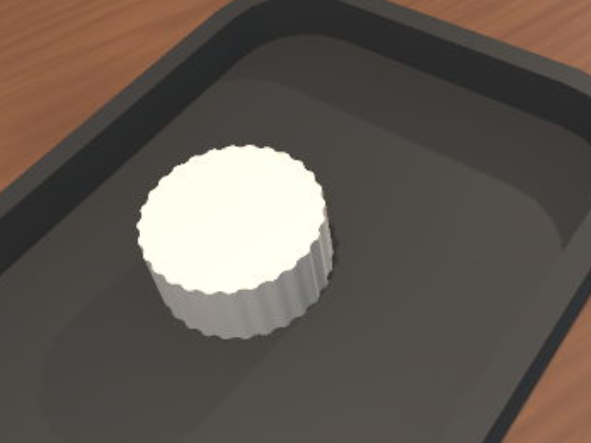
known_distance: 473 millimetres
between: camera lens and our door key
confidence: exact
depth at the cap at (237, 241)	134 millimetres.
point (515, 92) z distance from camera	161 millimetres.
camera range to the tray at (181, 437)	129 millimetres.
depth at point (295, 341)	137 millimetres.
